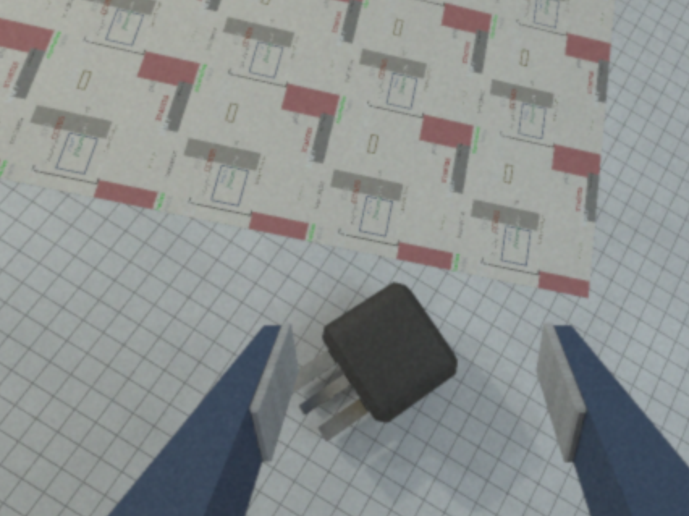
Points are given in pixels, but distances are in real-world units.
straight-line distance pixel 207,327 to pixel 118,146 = 8.6 cm.
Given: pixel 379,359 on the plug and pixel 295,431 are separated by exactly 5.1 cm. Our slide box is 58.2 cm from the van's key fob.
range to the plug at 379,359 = 16.4 cm.
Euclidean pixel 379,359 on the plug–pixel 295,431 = 5.1 cm.
